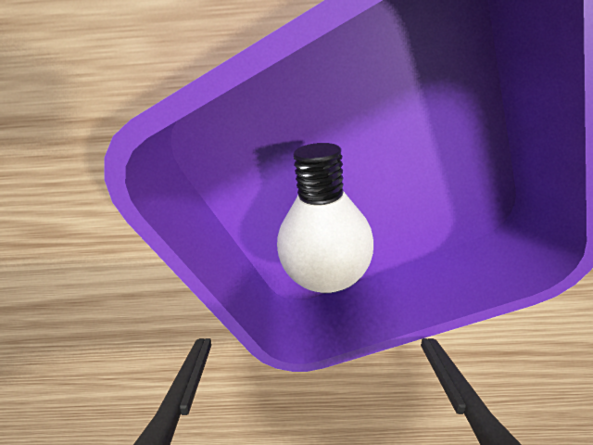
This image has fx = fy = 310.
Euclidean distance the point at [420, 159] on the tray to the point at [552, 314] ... 13.7cm
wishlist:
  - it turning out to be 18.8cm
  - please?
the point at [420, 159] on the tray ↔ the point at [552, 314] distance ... 13.7cm
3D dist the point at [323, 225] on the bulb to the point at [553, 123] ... 7.6cm
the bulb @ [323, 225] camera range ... 10.5cm
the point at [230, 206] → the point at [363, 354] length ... 8.7cm
